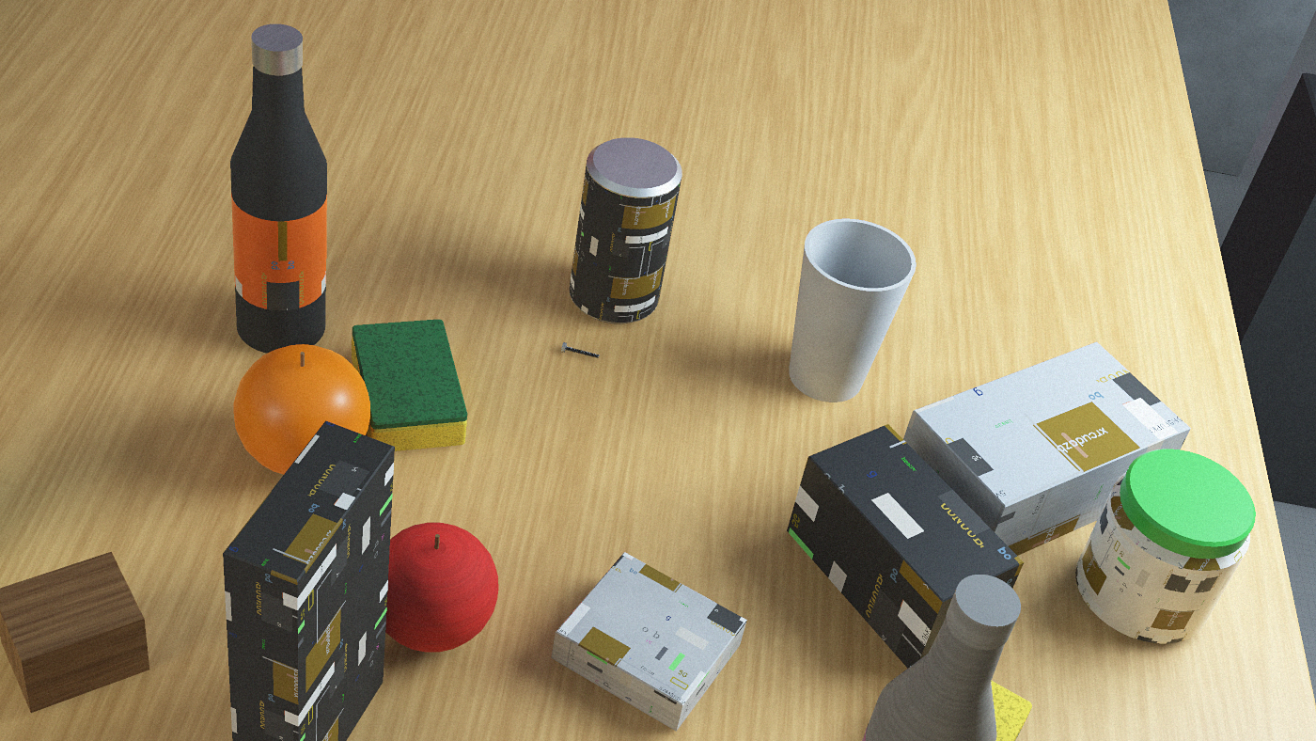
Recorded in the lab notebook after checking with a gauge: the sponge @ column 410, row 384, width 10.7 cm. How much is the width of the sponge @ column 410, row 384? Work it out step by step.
Actual size = 10.7 cm (given)
No estimate is needed, so the answer is 10.7 cm.
